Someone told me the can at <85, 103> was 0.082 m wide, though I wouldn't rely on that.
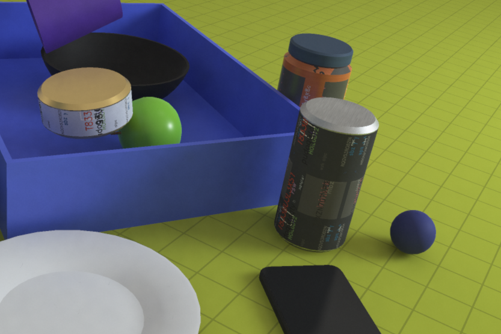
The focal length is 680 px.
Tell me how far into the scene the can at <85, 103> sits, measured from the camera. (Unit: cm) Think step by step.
Real size ≈ 8.1 cm
Edge pixels: (40, 107), (131, 98)
Apparent size = √((131 - 40)² + (107 - 98)²) = 91 px
Depth = focal length × real size / apparent size = 680 × 8.1 / 91 = 60.5 cm
